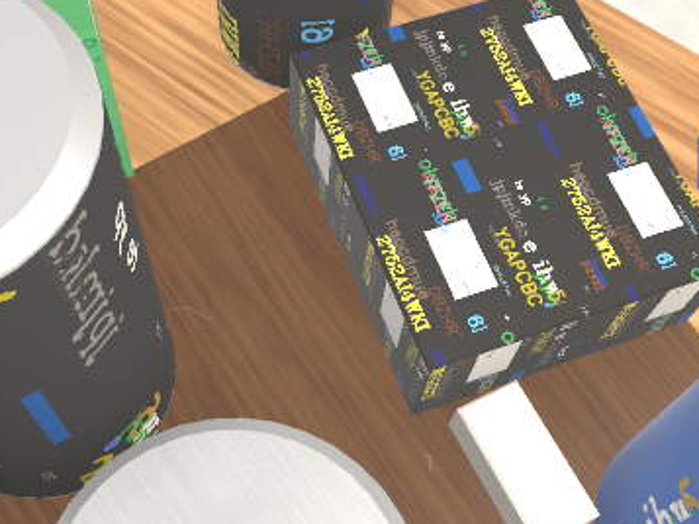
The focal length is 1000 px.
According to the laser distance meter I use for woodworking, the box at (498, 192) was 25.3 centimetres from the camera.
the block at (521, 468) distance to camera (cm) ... 24.2
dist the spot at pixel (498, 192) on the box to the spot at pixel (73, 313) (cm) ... 12.1
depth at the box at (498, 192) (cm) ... 25.3
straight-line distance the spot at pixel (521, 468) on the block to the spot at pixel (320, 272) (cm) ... 7.8
